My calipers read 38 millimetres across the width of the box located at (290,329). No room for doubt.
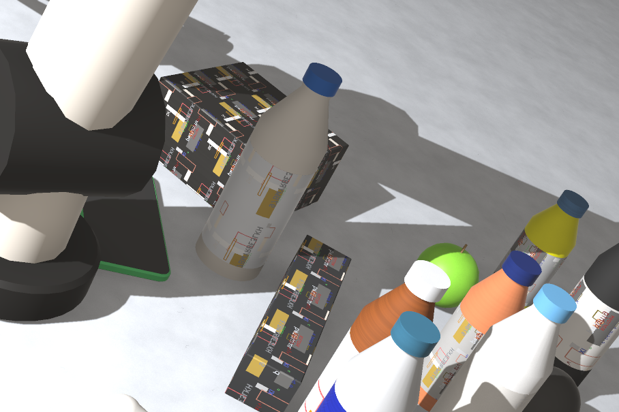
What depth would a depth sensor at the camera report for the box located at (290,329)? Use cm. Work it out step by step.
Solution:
Actual span ≈ 3.8 cm (given)
Edge pixels: (264, 313), (318, 341)
Span in the image = √((318 − 264)² + (341 − 313)²) = 61 px
Focal length ≈ 1100 px
Distance = focal length × actual span / span in the image = 1100 × 3.8 / 61 = 68.5 cm
